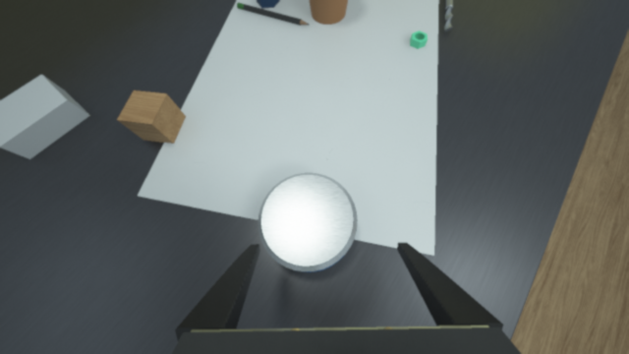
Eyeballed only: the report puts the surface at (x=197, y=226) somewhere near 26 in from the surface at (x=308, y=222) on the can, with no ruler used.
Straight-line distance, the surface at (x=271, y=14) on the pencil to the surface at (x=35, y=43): 14 in.
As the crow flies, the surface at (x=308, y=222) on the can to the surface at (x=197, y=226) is 4.7 in.
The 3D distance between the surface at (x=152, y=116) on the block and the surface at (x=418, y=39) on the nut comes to 12.9 in.
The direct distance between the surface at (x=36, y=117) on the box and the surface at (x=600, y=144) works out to 82.2 in.
